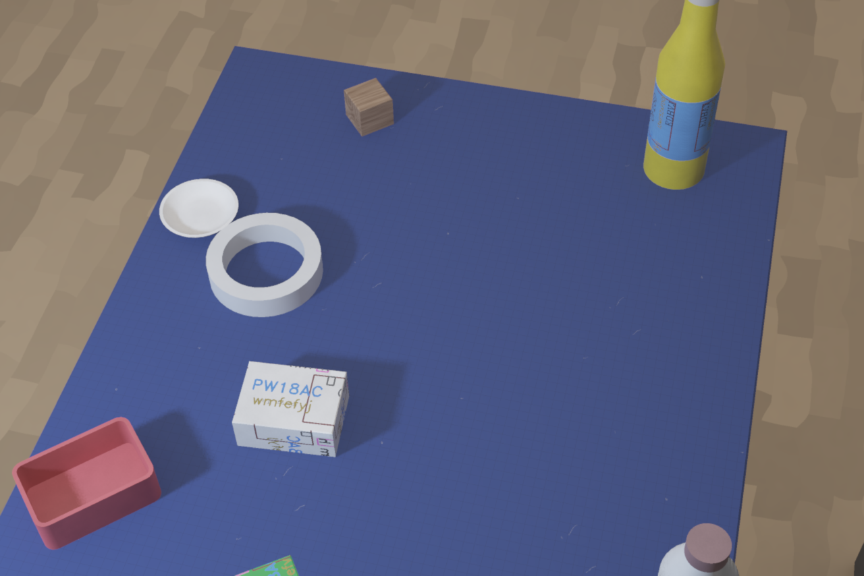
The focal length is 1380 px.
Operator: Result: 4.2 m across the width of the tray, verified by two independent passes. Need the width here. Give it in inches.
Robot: That 4.2 m doesn't fit this picture. I'd estimate 4.2 inches.
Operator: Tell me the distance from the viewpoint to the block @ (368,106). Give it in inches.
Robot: about 54.1 inches
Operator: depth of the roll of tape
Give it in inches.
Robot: about 48.9 inches
